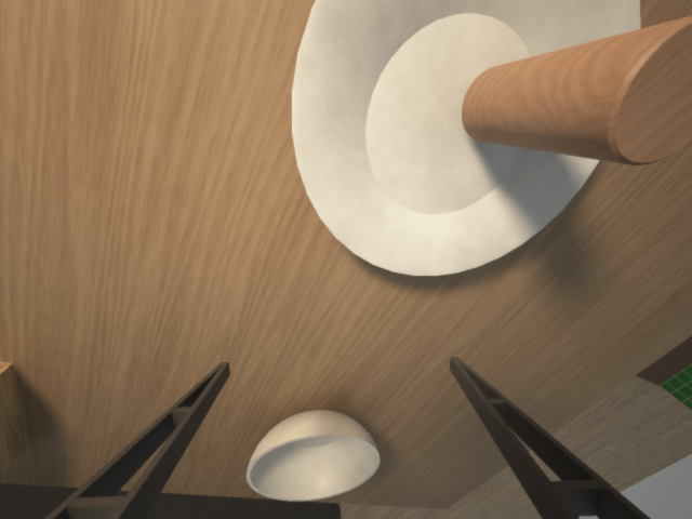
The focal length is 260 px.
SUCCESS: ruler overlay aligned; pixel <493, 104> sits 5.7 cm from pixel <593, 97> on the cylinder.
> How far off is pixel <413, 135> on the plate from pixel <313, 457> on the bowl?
40.4 cm
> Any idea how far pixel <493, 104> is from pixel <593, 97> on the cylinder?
5.7 cm
